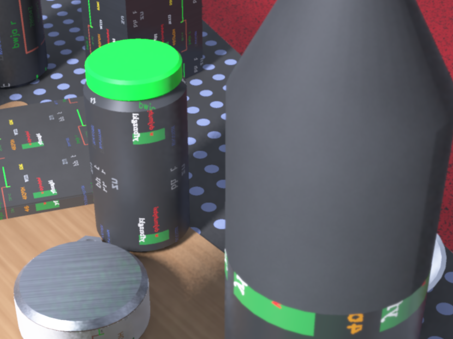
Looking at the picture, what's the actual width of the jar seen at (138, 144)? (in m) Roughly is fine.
0.07 m
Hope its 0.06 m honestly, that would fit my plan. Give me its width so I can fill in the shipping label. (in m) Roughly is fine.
0.07 m
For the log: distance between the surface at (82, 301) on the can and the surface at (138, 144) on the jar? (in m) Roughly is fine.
0.11 m
